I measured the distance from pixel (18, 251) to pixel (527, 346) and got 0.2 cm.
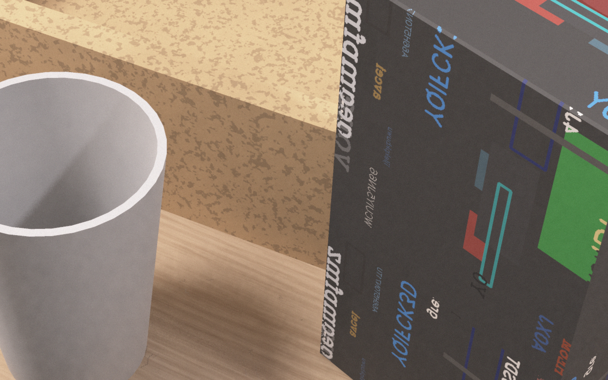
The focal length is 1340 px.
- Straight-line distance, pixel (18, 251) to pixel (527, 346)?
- It looks closer to 15.7 cm, so I'd double-check that 0.2 cm.
